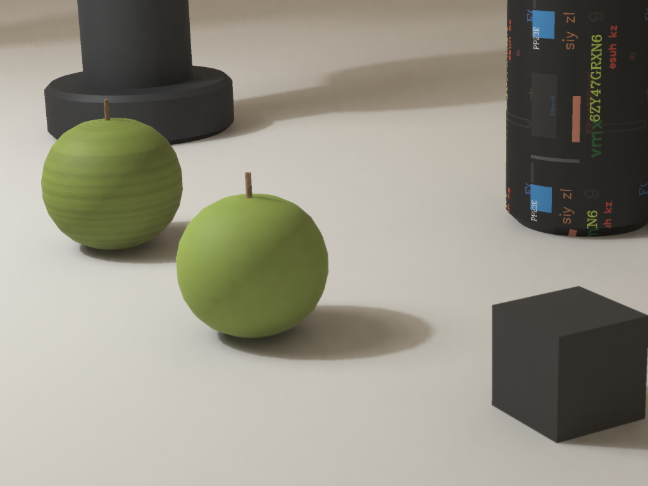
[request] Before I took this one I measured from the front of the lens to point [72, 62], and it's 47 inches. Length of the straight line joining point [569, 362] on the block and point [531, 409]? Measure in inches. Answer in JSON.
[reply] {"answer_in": 1}
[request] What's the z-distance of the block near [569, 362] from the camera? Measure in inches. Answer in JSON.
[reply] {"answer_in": 17}
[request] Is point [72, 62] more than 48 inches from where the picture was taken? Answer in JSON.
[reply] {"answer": false}
